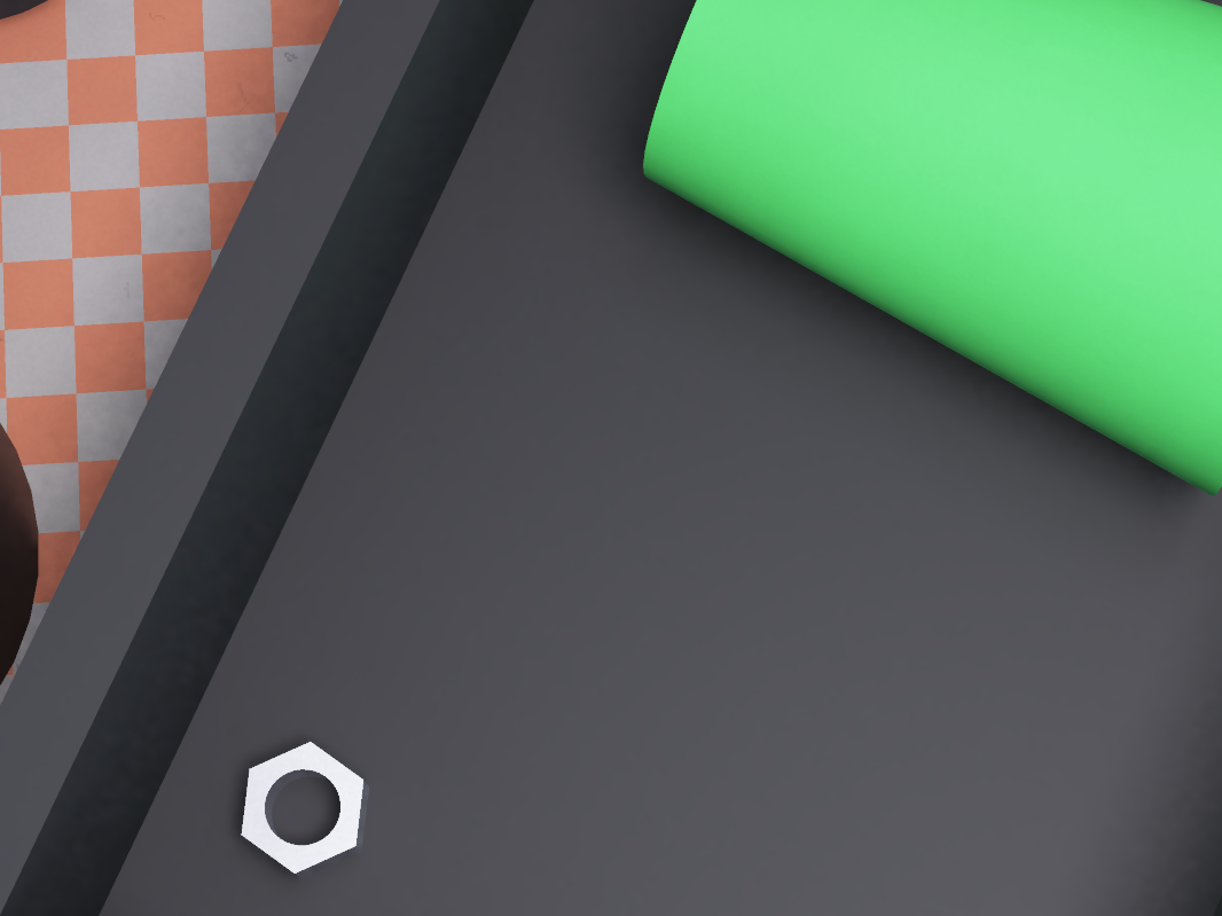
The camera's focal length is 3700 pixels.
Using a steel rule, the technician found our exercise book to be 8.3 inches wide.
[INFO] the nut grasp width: 0.9 inches.
